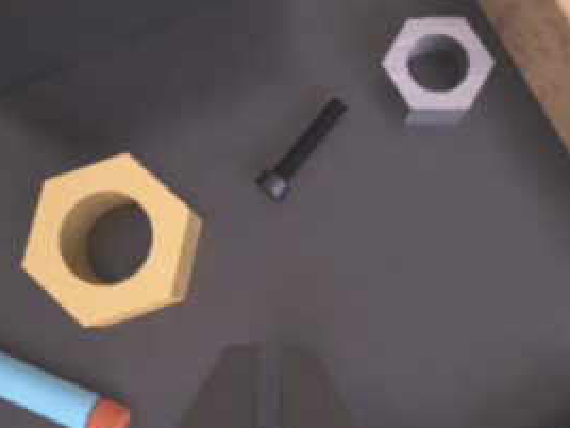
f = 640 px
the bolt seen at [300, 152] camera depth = 17.6 cm
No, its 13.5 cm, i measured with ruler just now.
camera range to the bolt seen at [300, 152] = 13.5 cm
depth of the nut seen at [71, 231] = 12.9 cm
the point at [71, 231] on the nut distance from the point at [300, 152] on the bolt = 5 cm
